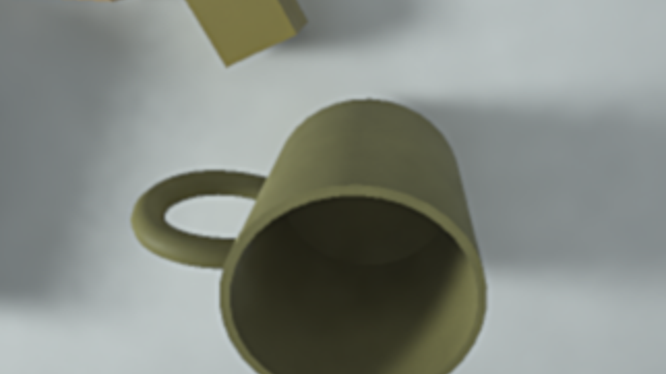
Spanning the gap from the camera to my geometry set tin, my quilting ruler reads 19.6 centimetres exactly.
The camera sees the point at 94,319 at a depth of 29.2 centimetres.
